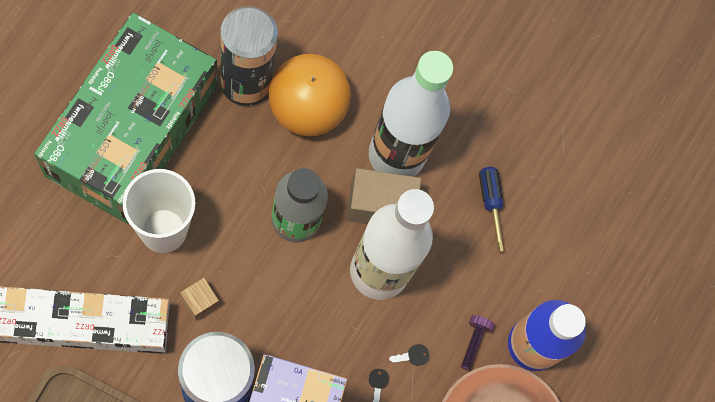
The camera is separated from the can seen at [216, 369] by 104 cm.
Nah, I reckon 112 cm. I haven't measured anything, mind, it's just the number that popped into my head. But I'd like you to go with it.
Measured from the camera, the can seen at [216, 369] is 104 cm away.
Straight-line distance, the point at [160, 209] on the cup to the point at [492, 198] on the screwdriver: 33 cm.
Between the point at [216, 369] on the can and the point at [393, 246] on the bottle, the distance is 19 cm.
